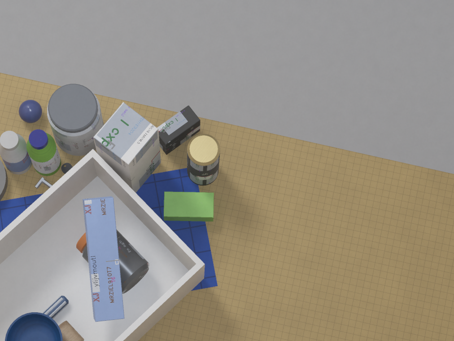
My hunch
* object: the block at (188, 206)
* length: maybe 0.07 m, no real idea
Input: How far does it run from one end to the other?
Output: That's around 0.08 m.
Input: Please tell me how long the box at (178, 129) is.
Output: I'd say 0.08 m.
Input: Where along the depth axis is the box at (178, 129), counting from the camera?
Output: Maybe 2.23 m.
